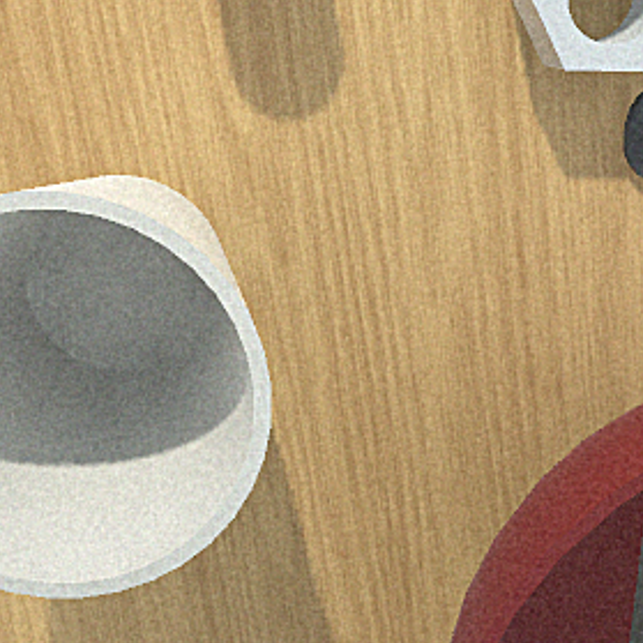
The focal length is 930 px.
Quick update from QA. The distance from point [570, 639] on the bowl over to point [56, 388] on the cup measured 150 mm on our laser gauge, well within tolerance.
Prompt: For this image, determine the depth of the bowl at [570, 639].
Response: 258 mm

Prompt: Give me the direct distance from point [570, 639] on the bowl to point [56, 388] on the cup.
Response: 150 mm

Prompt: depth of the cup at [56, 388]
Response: 214 mm

